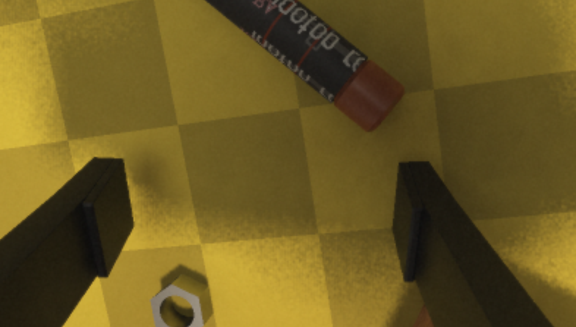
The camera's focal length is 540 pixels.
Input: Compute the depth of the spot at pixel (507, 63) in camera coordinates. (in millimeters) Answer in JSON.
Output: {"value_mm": 112}
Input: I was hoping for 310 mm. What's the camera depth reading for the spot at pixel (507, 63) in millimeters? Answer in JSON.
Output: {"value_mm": 112}
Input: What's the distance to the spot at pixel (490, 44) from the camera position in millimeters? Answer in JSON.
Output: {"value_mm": 112}
